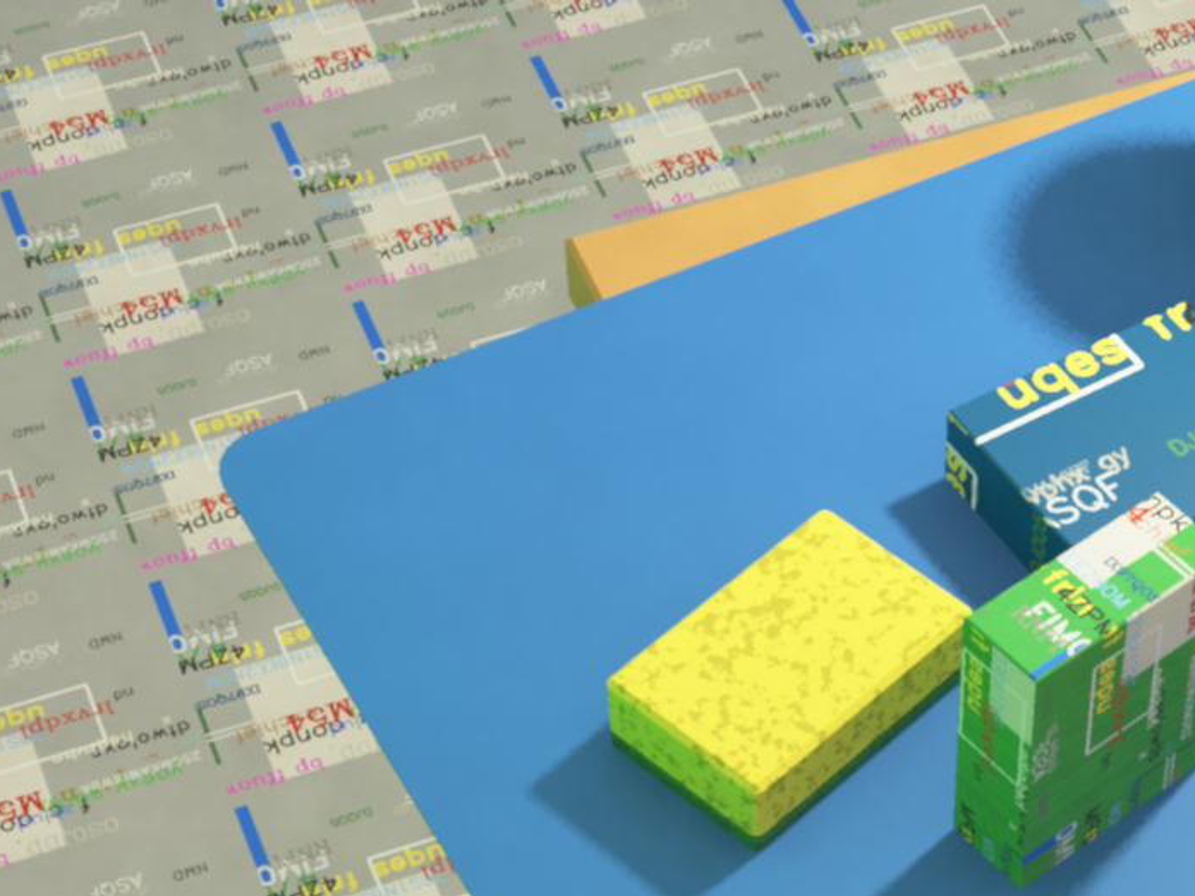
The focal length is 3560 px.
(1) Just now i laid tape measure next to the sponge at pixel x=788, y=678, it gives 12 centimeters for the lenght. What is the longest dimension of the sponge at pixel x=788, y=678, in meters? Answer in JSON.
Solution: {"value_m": 0.12}
